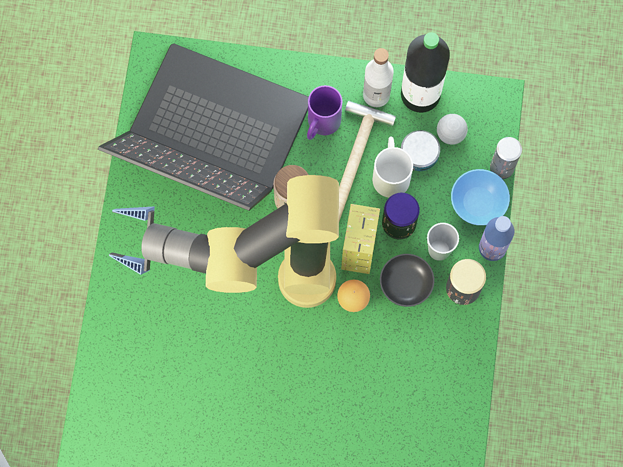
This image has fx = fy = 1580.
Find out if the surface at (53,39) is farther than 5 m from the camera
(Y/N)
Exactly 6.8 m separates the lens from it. Y
